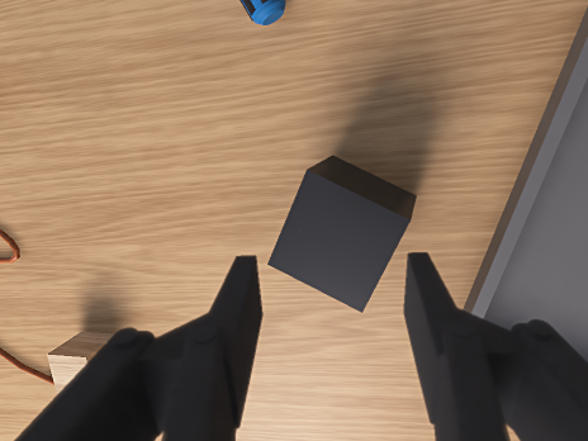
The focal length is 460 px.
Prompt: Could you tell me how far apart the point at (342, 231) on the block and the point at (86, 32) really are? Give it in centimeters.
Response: ~18.9 cm

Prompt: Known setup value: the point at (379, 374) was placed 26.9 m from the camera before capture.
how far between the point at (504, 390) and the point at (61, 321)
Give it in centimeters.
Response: ~32.2 cm

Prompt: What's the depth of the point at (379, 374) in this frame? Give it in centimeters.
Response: I think there's been a mix-up: it looks like 26.9 cm, not 26.9 m.

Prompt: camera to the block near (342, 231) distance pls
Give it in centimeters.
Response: ~20 cm

